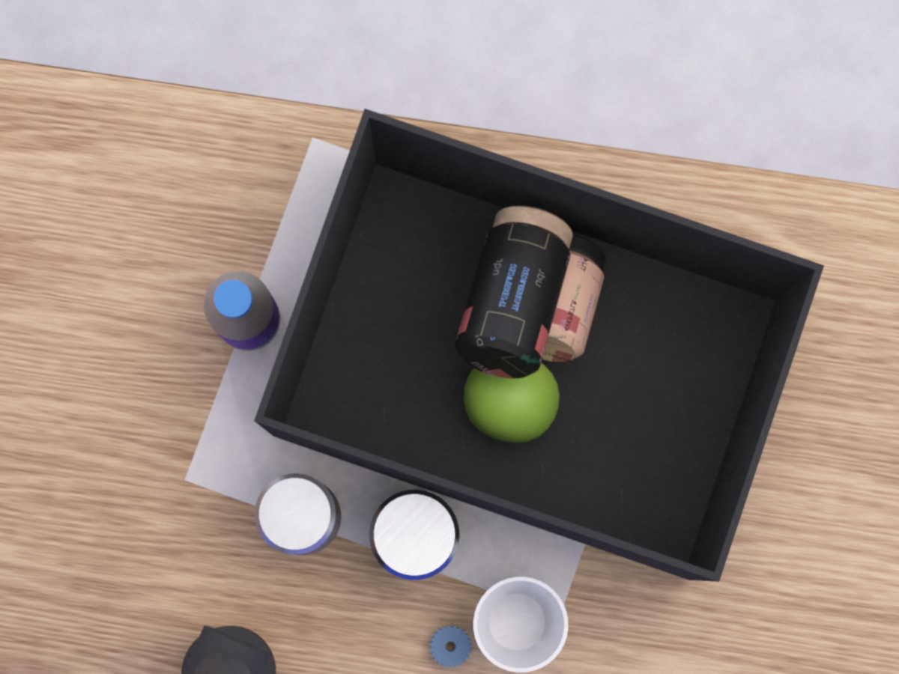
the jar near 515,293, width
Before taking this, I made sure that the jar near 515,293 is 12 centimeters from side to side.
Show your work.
Actual size = 12.0 cm (given)
So the width is 12.0 cm.
